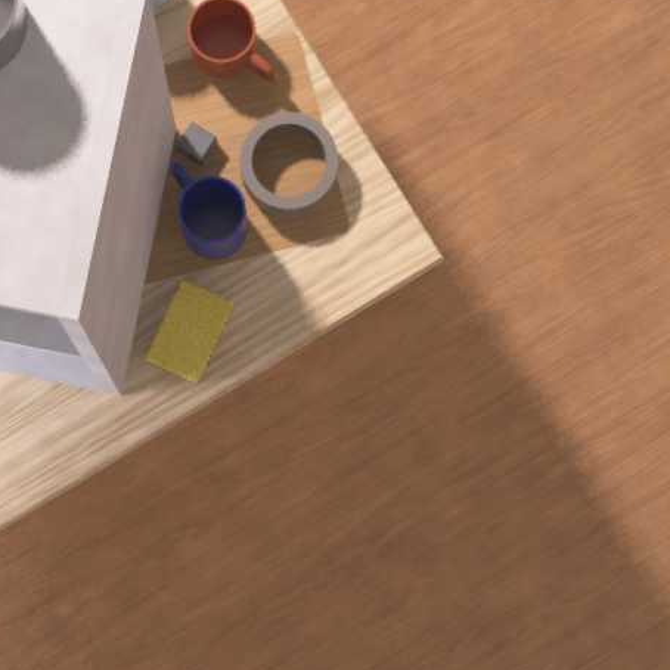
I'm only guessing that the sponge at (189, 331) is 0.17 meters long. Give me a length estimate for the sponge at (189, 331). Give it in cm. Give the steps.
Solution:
Depth ≈ 286.8 cm
Opposite edges: (170, 373), (208, 291)
Size in pixels = √((208 − 170)² + (373 − 291)²) = 90 px
Focal length ≈ 2830 px
Real size = depth × size in pixels ÷ focal length = 286.8 × 90 ÷ 2830 = 9.1 cm
